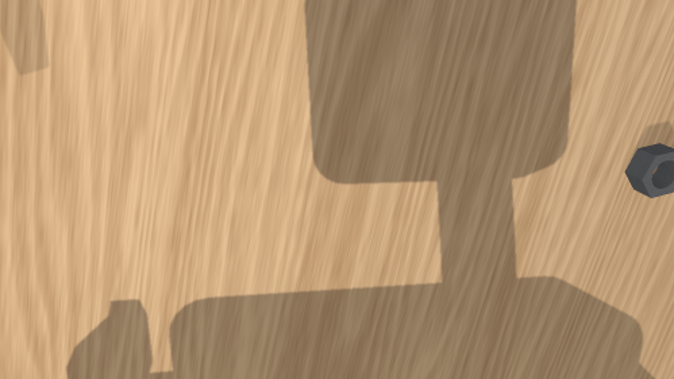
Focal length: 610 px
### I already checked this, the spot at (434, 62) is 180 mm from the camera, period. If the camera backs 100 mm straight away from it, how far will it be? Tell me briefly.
Going by the figure you gave, it's 280 mm.

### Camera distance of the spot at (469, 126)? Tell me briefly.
It's 192 mm away.

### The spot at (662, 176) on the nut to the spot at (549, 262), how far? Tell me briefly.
I get 49 mm.

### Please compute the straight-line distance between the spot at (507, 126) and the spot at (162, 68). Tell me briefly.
Straight line: 107 mm.

